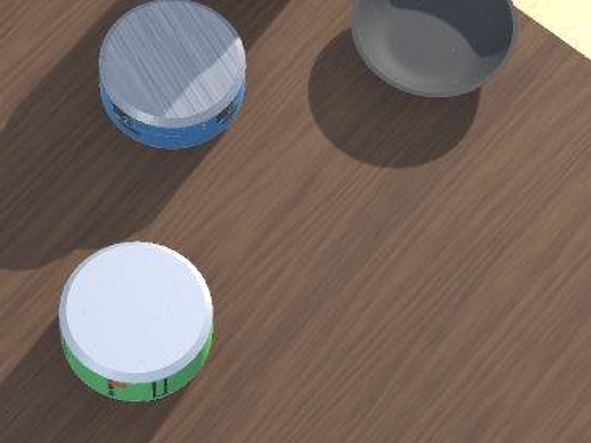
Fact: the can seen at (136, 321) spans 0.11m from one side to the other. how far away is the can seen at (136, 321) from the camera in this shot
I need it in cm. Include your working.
True size = 11.0 cm, as given
Opposite edges: (59, 321), (212, 321)
Size in pixels = 212 - 59 = 153 px
Focal length ~ 2840 px
Distance from the camera = focal length * true size / size in pixels = 2840 * 11.0 / 153 = 204.2 cm
